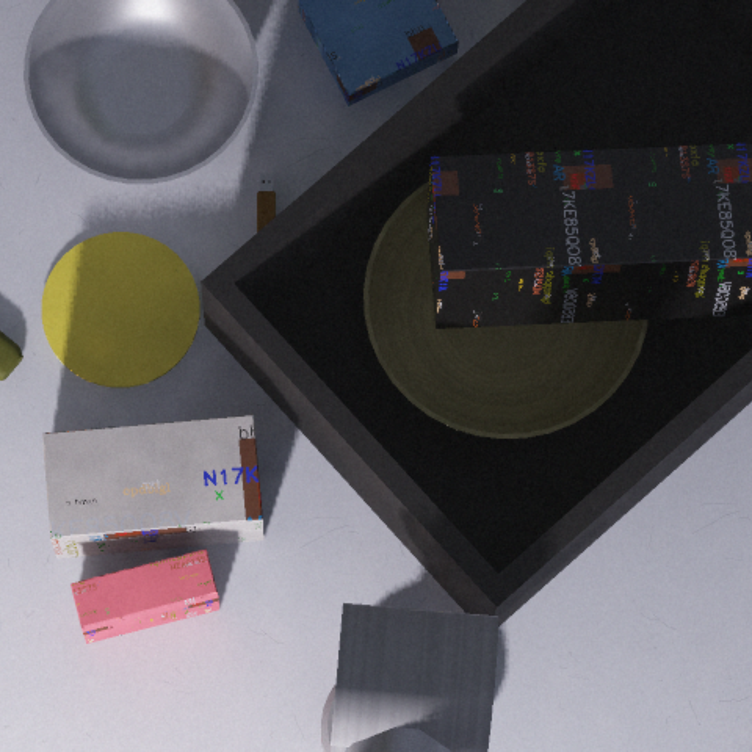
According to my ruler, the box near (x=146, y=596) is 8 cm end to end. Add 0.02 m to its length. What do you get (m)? 0.1 m
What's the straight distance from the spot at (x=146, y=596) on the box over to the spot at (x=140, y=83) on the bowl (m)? 0.33 m
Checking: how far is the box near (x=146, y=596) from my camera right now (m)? 2.45 m
